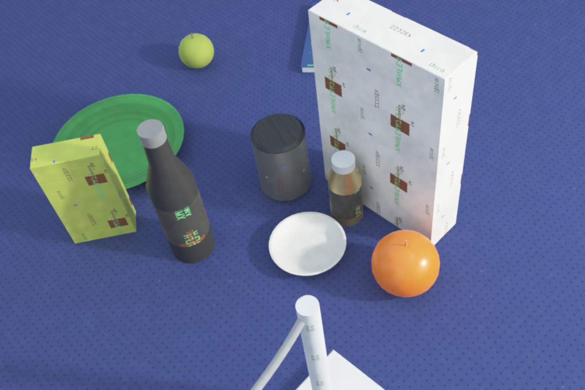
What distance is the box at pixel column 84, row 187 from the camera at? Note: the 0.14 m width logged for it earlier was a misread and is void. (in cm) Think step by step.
Physical size: about 9.5 cm
Endpoints: (51, 204), (118, 173)
Size in the image = sqrt((118 - 51)^2 + (204 - 173)^2) = 74 px
Focal length: about 690 px
Distance from the camera = focal length * physical size / size in the image = 690 * 9.5 / 74 = 88.6 cm
